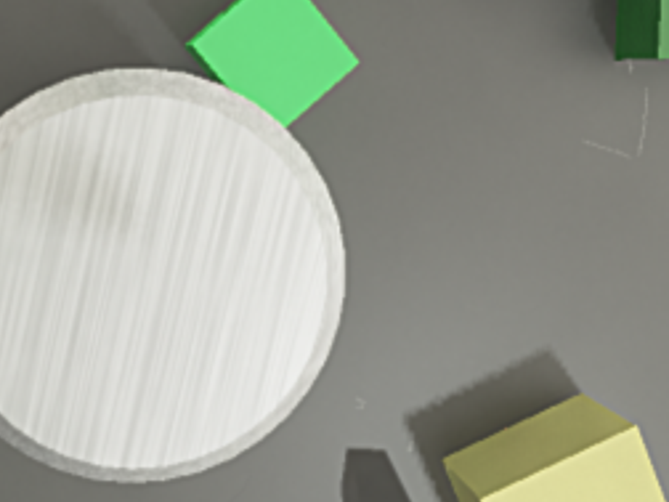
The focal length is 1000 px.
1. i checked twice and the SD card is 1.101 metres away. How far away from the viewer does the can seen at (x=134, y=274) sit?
0.149 metres
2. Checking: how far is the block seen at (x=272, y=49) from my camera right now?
0.252 metres
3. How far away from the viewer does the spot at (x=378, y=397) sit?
0.296 metres
